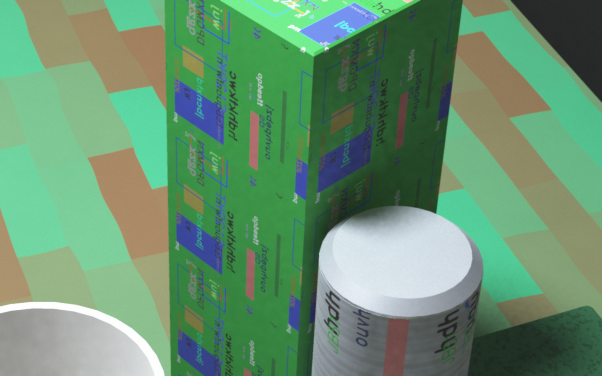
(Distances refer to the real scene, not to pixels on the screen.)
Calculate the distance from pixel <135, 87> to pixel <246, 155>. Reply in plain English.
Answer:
It comes to 284 millimeters.
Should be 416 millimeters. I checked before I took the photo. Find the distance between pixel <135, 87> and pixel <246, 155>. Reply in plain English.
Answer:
You said it's 416 millimeters.
